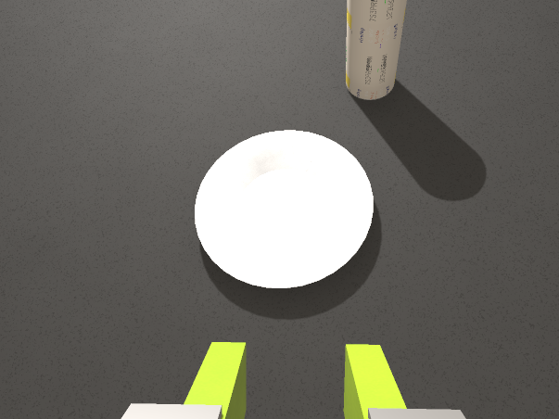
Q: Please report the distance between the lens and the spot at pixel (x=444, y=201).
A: That's 45 cm.
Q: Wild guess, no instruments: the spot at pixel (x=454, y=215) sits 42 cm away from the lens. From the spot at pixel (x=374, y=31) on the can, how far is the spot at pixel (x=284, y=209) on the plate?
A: Approximately 18 cm.
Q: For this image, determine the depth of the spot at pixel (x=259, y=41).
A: About 58 cm from the camera.
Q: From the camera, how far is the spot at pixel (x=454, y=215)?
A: About 44 cm from the camera.
